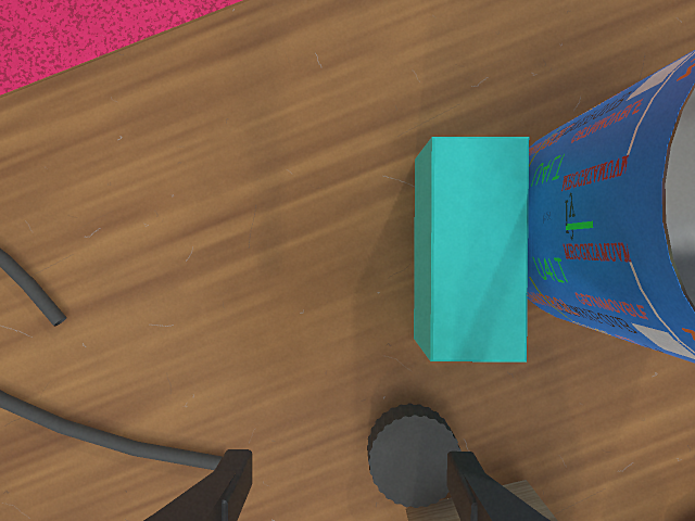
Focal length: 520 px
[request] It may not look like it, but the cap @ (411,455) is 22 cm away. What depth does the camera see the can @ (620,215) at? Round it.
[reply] Relative to the camera, the can @ (620,215) sits at a depth of 12 cm.
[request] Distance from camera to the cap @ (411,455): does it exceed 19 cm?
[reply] yes
